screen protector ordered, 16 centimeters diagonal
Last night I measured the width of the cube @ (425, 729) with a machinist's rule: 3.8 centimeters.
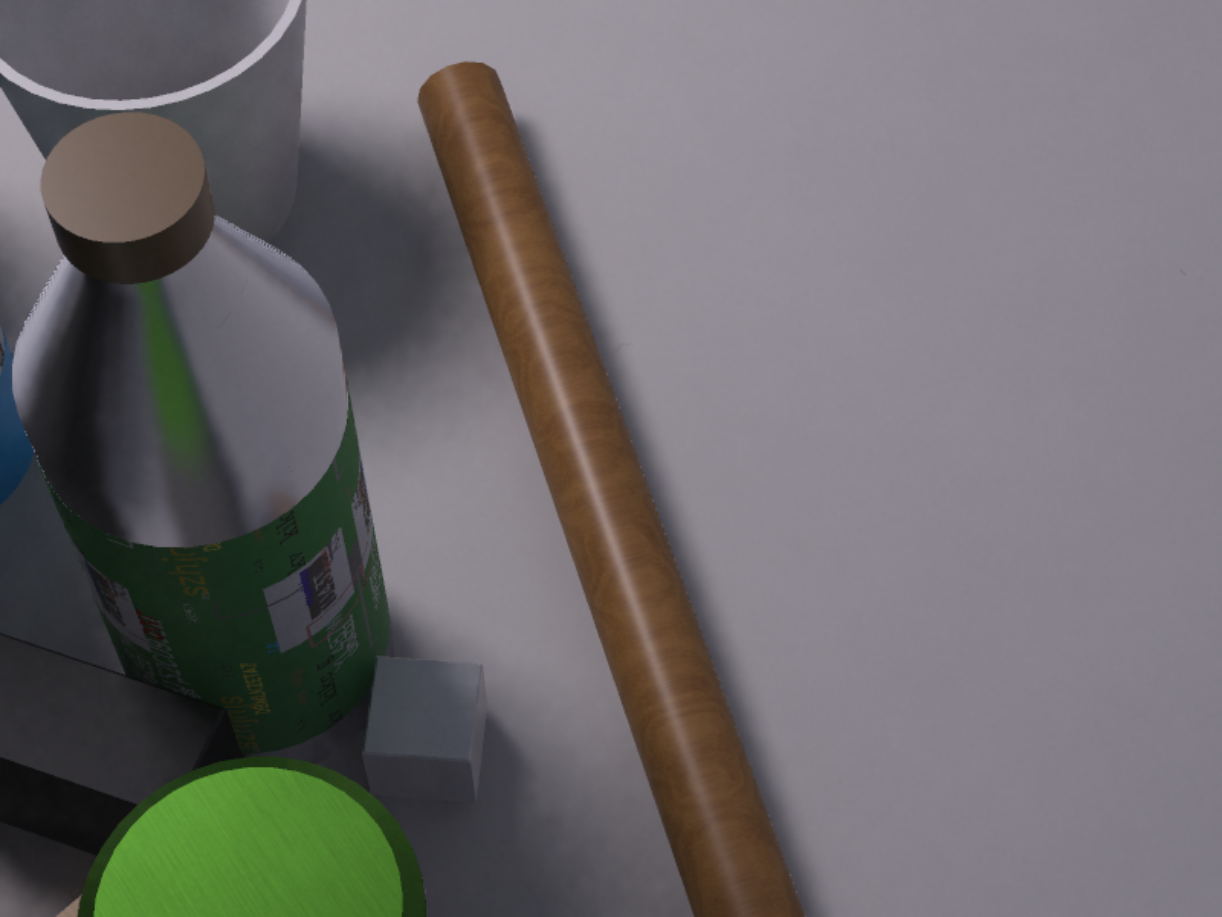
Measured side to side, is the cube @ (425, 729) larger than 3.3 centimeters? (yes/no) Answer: yes
